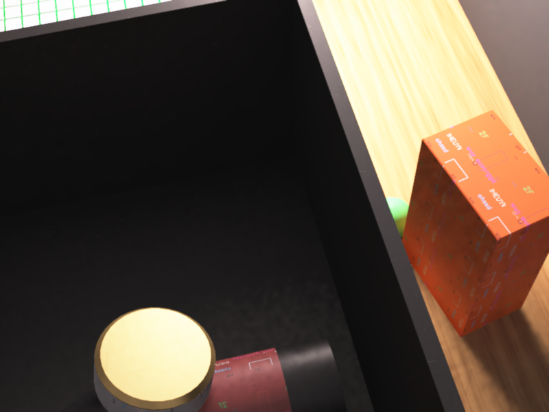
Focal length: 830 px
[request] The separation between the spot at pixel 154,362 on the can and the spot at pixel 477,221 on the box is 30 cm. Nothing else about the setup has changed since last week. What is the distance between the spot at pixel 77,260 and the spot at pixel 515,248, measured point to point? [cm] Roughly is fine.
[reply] about 47 cm
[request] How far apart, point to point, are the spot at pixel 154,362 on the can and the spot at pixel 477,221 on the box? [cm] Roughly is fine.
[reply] 30 cm
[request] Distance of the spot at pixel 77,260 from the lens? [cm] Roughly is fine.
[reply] about 91 cm
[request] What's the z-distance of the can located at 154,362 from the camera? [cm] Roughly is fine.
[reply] about 69 cm
